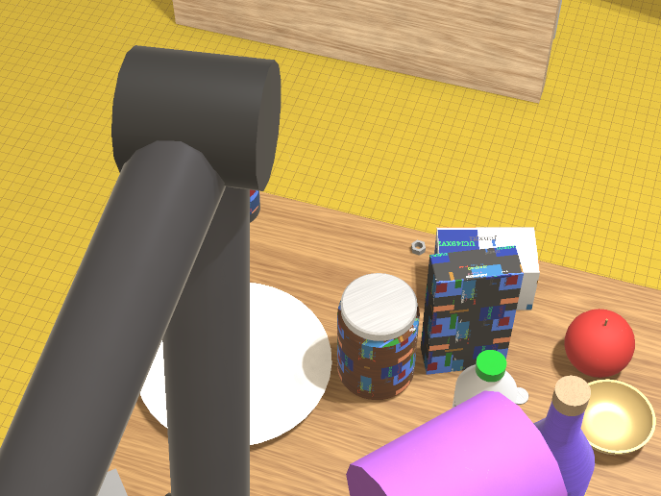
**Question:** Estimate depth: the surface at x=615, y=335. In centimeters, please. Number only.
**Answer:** 131.2

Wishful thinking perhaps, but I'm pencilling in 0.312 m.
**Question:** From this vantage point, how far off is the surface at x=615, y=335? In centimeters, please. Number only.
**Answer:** 131.2

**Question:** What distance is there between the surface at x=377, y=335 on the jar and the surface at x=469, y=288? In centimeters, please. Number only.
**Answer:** 10.8

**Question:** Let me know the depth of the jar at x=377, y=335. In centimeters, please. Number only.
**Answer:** 124.2

